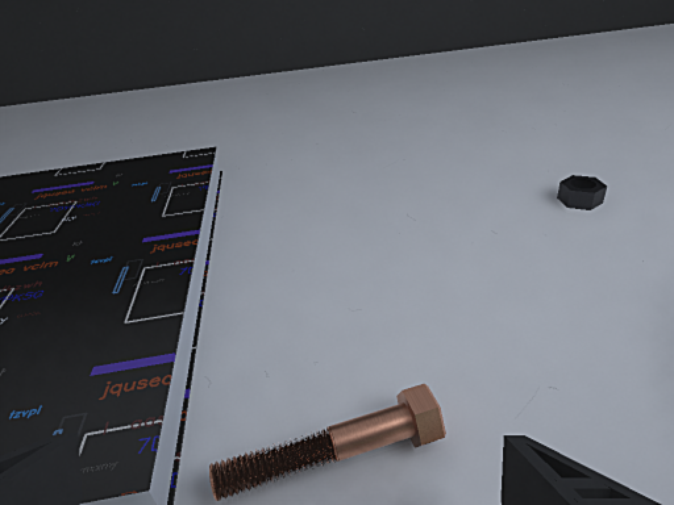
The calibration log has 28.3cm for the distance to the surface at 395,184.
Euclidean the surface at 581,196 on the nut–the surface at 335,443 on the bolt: 18.5cm
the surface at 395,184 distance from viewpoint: 28.3cm
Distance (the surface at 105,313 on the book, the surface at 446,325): 12.9cm
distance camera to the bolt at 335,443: 12.7cm
